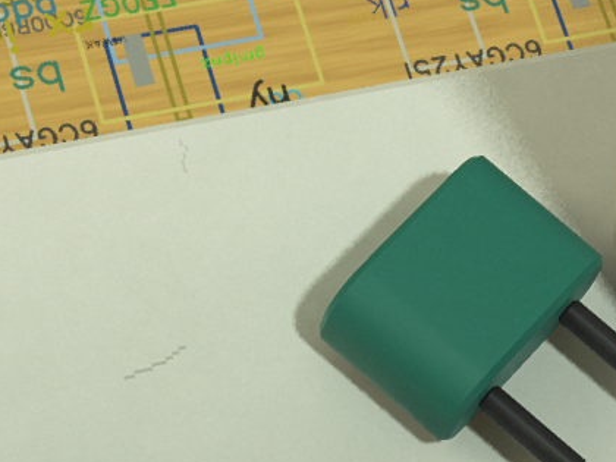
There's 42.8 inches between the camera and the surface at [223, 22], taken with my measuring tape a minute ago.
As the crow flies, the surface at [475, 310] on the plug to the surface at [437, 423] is 0.6 inches.
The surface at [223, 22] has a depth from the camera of 42.8 inches.
